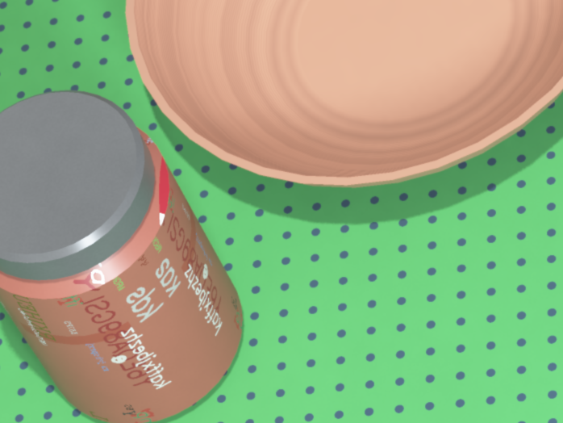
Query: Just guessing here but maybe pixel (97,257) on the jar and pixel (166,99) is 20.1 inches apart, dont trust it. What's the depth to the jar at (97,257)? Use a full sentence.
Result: The camera sees the jar at (97,257) at a depth of 42 inches.
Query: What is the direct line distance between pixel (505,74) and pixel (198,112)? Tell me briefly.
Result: Straight-line distance, pixel (505,74) to pixel (198,112): 4.2 inches.
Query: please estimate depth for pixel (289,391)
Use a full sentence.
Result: Measured from the camera, pixel (289,391) is 45.1 inches away.
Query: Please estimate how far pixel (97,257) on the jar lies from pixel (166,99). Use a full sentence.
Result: The direct distance between pixel (97,257) on the jar and pixel (166,99) works out to 4.5 inches.
